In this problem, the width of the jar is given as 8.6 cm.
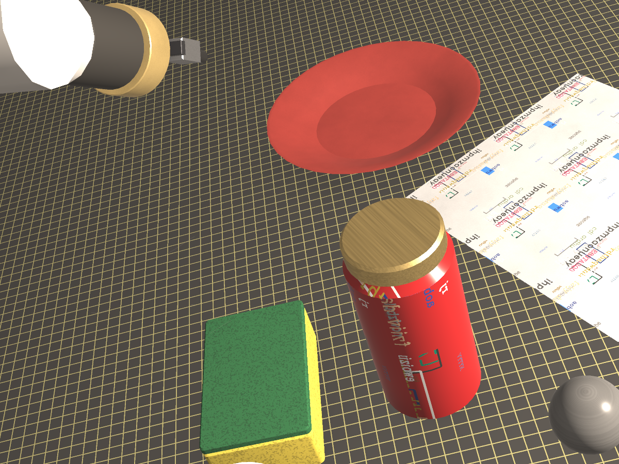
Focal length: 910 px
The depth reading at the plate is 115 cm.
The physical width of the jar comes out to 8.6 cm.
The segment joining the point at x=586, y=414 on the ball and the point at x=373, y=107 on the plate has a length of 56 cm.
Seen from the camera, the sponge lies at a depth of 79.9 cm.
